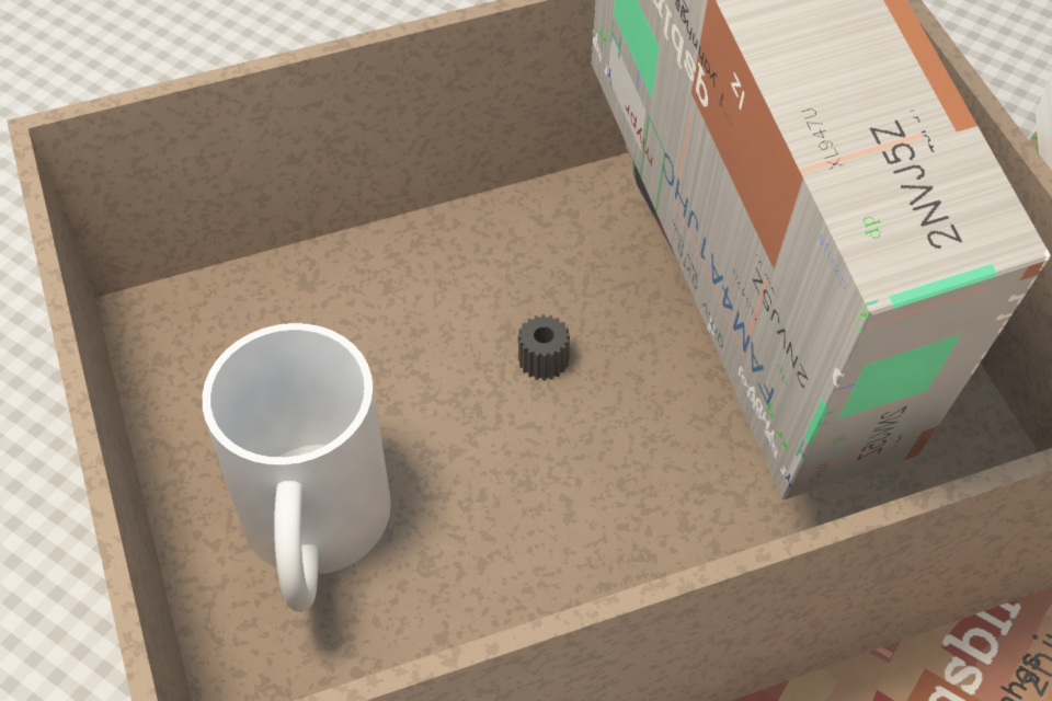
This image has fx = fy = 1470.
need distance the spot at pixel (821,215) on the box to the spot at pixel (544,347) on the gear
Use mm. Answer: 250 millimetres
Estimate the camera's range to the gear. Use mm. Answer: 674 millimetres
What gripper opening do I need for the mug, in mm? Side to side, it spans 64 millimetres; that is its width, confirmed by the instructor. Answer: 64 millimetres
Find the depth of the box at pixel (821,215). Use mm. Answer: 443 millimetres
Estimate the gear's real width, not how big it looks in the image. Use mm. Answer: 23 millimetres
